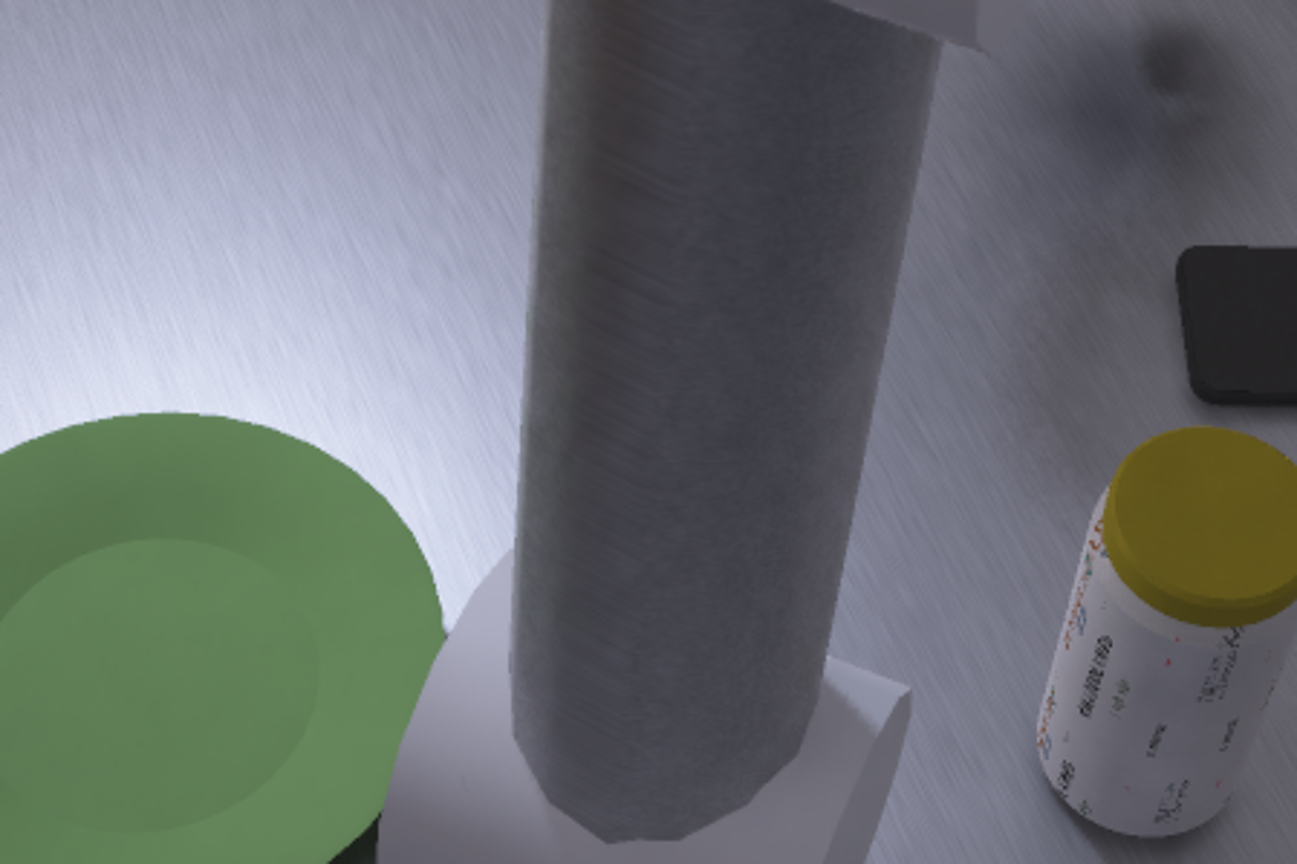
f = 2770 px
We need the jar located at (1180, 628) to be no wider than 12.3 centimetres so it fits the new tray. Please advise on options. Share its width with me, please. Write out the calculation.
Depth ≈ 85.3 cm
Edge pixels: (1072, 589), (1281, 672)
Apparent size = sqrt((1281 - 1072)^2 + (672 - 589)^2) = 225 px
Physical size = depth * apparent size / focal length = 85.3 * 225 / 2770 = 6.9 cm
